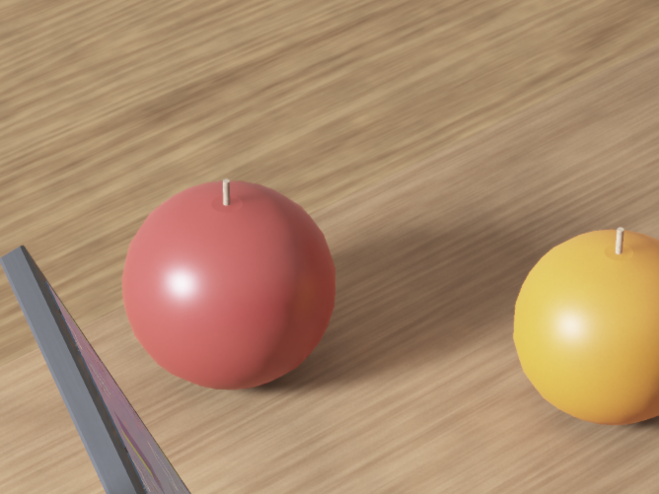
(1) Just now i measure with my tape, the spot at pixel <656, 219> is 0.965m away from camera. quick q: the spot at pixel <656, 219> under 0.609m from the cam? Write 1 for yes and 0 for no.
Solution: 0
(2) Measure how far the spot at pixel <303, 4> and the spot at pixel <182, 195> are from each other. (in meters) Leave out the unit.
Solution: 1.652
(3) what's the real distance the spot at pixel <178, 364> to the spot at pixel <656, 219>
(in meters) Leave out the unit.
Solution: 0.202
